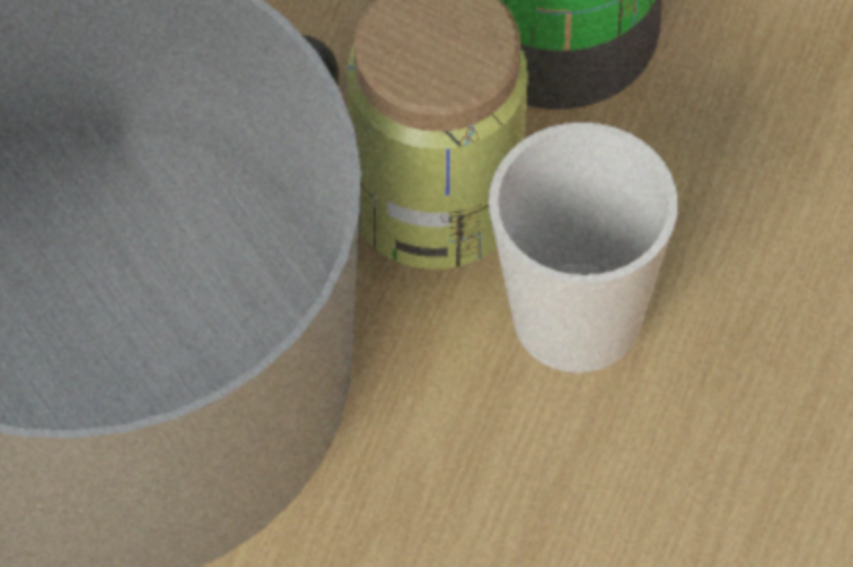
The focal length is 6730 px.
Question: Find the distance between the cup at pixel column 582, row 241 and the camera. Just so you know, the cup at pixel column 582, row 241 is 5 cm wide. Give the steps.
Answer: Physical size = 5.0 cm (given)
Endpoints: (491, 219), (657, 271)
Size in the image = sqrt((657 - 491)^2 + (271 - 219)^2) = 174 px
Distance = focal length * physical size / size in the image = 6730 * 5.0 / 174 = 193.4 cm
